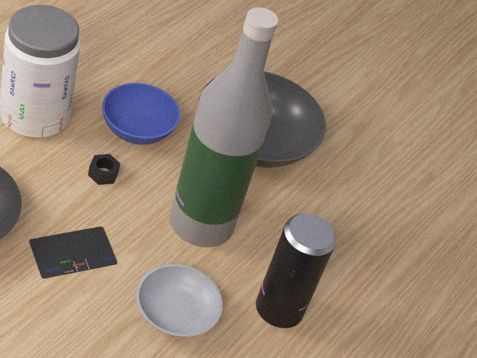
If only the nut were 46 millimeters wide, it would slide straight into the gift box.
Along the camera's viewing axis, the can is 1027 millimeters out.
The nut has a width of 33 millimeters.
